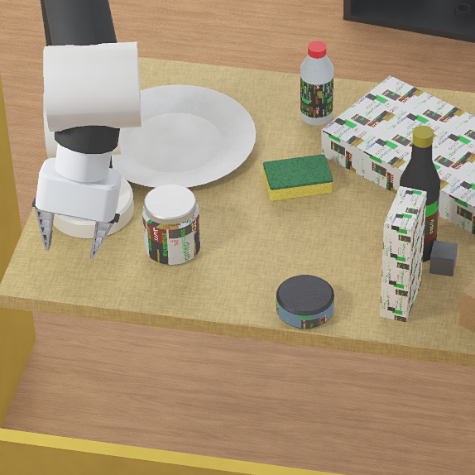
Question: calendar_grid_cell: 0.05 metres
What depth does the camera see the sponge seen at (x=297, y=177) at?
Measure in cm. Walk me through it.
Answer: Real span ≈ 10.5 cm
Endpoints: (265, 181), (330, 172)
Span in the image = sqrt((330 - 265)^2 + (181 - 172)^2) = 66 px
Focal length ≈ 1860 px
Distance = focal length * real span / span in the image = 1860 * 10.5 / 66 = 295.9 cm
